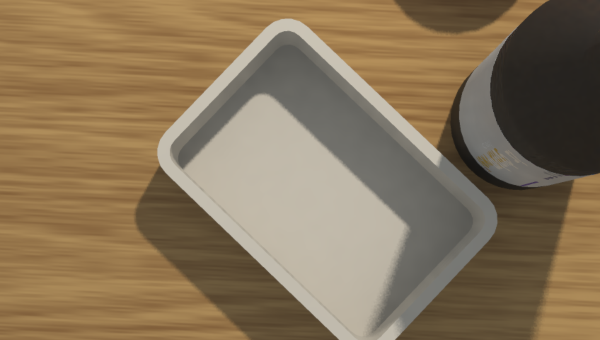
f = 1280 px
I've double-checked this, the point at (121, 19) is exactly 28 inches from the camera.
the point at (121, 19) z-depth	28 inches
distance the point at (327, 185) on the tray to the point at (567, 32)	9 inches
